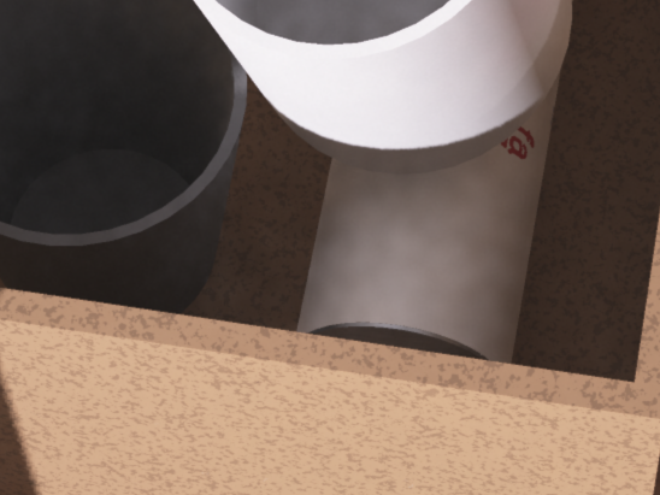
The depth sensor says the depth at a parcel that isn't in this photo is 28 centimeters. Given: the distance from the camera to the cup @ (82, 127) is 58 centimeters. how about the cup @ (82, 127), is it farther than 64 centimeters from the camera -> Nope.
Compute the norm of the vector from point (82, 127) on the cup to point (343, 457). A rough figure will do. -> Approximately 11 centimeters.
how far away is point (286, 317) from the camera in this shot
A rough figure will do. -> Approximately 57 centimeters.
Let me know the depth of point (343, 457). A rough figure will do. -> Approximately 50 centimeters.
